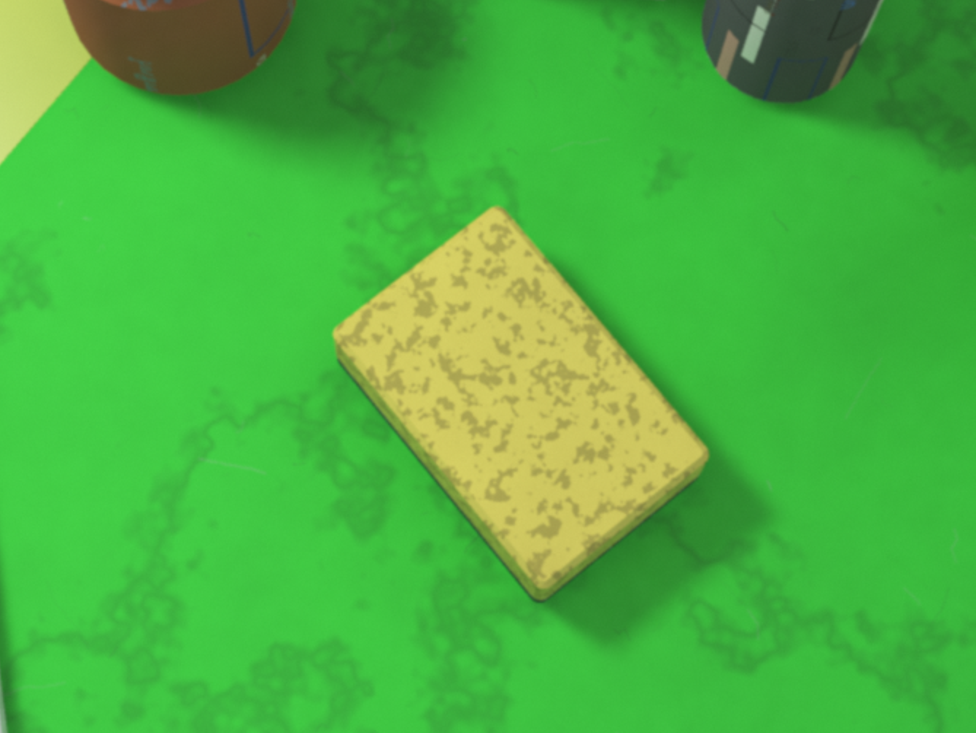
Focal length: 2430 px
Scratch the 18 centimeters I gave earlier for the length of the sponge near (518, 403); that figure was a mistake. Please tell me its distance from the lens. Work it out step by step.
Physical size: about 10.6 cm
Edge pixels: (411, 269), (628, 535)
Apparent size = sqrt((628 - 411)^2 + (535 - 269)^2) = 343 px
Depth = focal length * physical size / apparent size = 2430 * 10.6 / 343 = 75.1 cm
